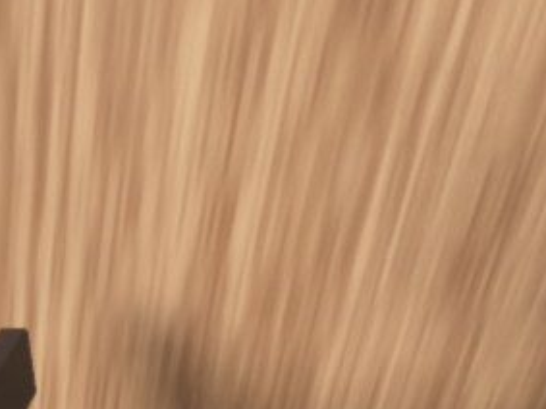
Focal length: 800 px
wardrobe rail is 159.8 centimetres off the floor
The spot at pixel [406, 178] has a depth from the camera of 17.1 centimetres.
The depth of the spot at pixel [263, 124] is 17 centimetres.
